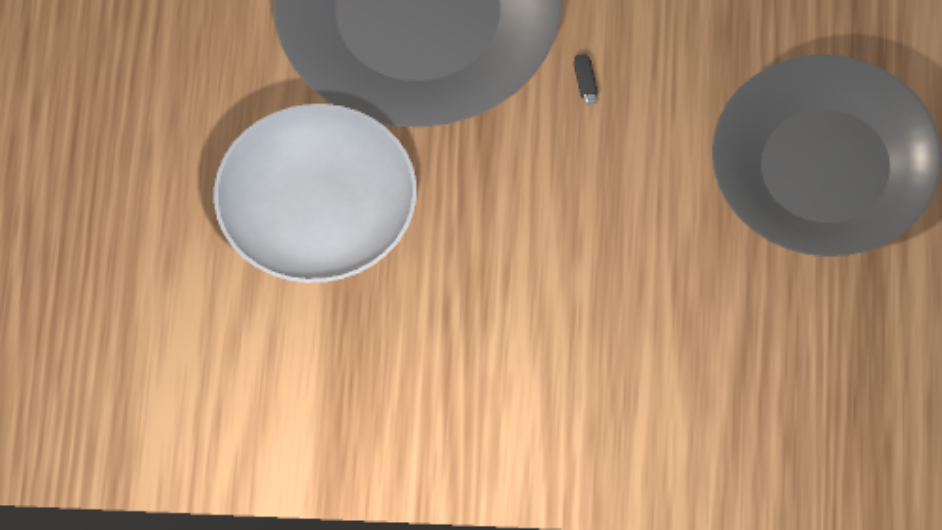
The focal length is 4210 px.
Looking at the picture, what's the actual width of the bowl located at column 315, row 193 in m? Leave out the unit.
0.14
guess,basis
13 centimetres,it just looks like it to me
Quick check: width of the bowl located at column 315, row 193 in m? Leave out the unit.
0.14
